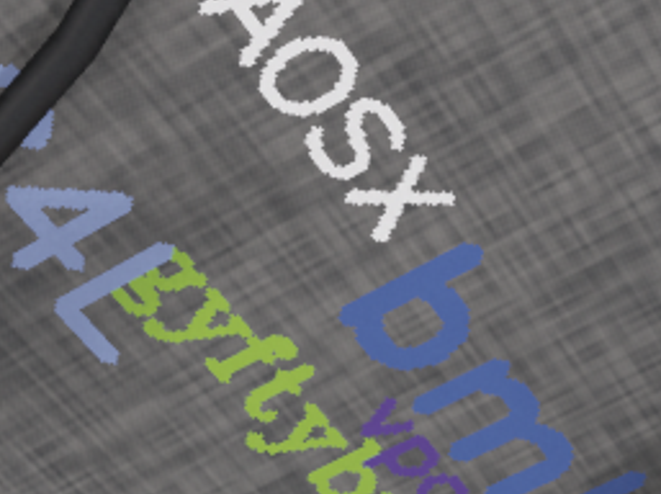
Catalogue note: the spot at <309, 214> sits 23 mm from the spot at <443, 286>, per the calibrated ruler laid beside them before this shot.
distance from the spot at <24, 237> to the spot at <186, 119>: 31 mm
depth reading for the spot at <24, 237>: 238 mm
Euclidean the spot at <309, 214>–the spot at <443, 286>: 23 mm
